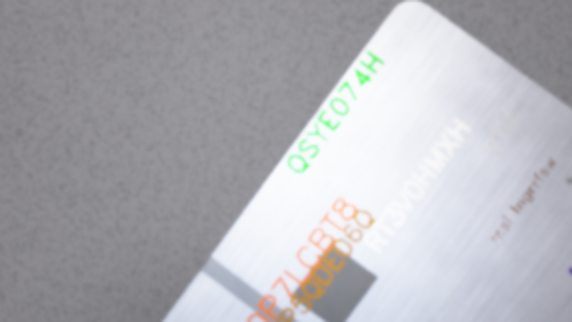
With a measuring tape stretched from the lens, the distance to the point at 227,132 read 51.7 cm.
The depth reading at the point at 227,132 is 51.7 cm.
